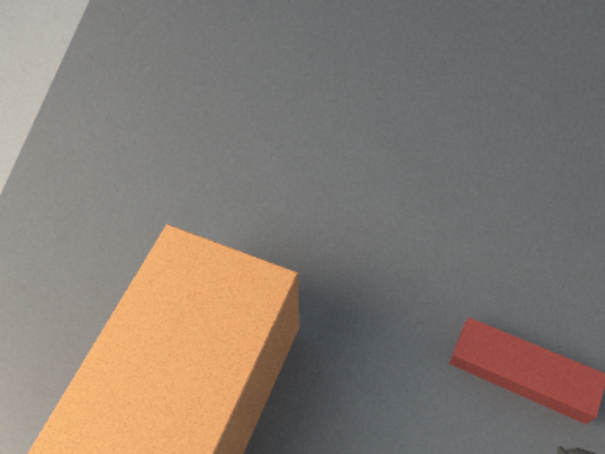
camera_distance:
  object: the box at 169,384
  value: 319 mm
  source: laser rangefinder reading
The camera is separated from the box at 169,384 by 319 mm.
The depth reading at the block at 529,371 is 396 mm.
